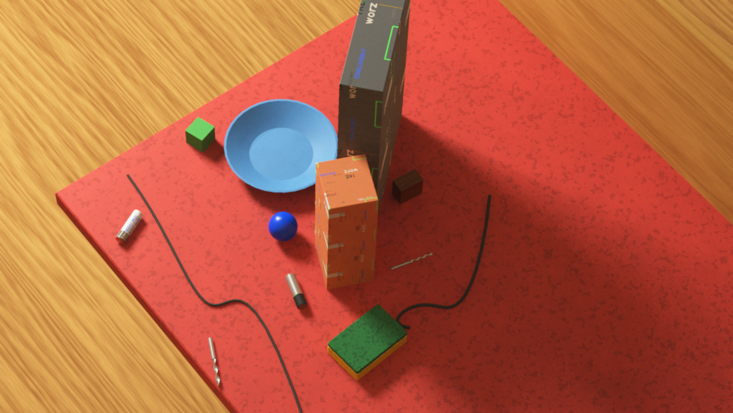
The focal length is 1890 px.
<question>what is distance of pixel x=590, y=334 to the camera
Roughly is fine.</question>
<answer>2.5 meters.</answer>
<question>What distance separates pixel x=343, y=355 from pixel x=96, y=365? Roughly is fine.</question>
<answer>0.9 meters.</answer>
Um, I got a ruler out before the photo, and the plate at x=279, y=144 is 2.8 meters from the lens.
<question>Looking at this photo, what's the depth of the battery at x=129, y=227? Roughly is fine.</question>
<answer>2.7 meters.</answer>
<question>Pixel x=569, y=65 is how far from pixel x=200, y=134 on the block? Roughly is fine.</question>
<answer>0.6 meters.</answer>
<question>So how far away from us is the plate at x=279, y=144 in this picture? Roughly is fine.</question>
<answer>2.8 meters.</answer>
